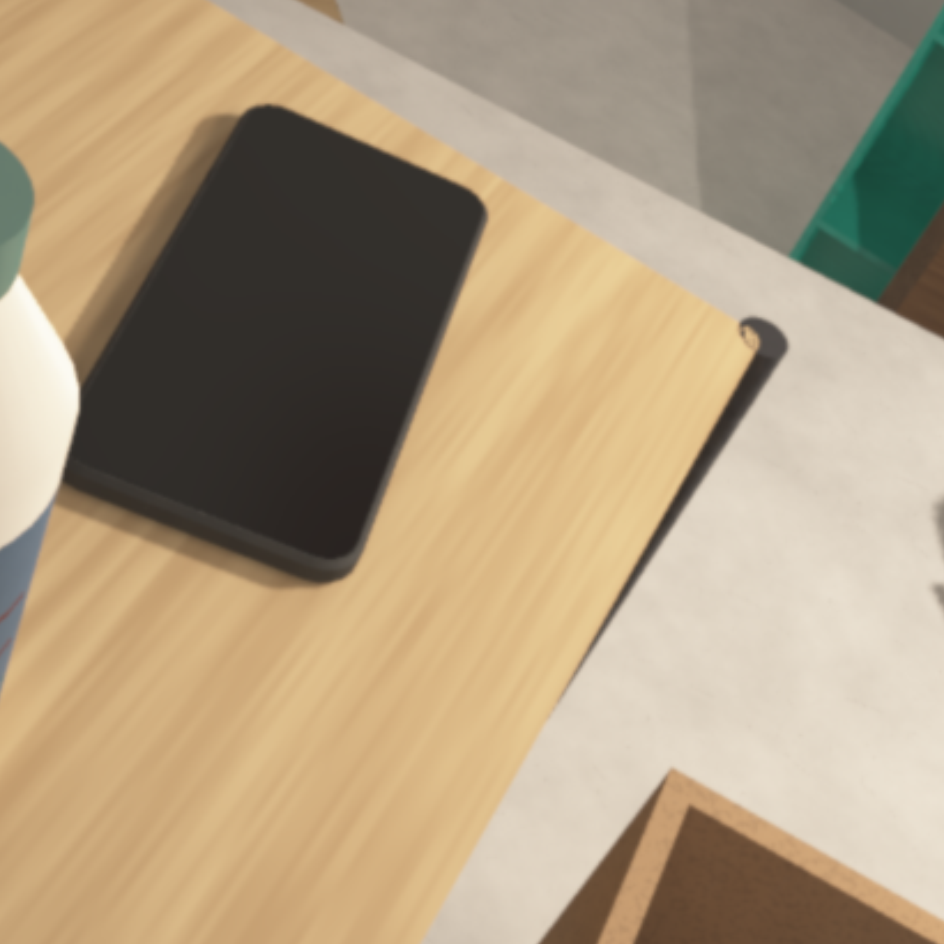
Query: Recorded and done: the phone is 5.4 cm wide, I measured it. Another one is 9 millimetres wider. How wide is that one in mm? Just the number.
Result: 63
